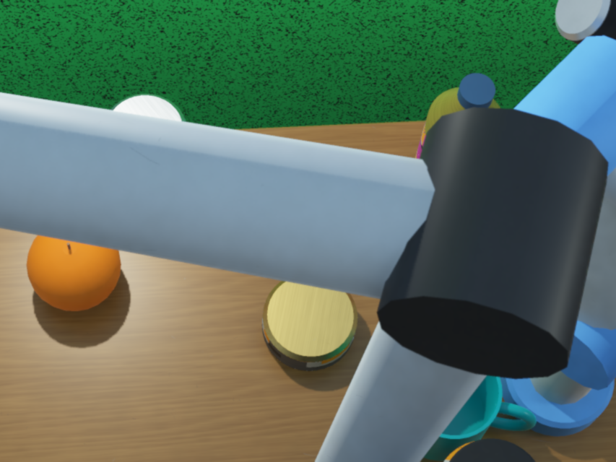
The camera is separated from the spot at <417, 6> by 181 centimeters.
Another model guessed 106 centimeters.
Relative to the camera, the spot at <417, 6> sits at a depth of 181 centimeters.
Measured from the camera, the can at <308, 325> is 120.4 centimeters away.
